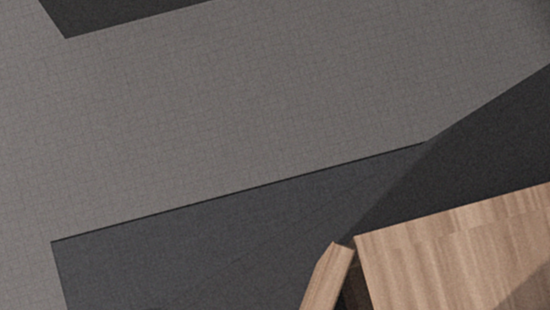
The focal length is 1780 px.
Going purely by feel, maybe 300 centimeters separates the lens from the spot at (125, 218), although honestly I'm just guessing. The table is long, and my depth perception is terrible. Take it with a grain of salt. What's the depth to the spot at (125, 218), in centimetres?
around 227 centimeters
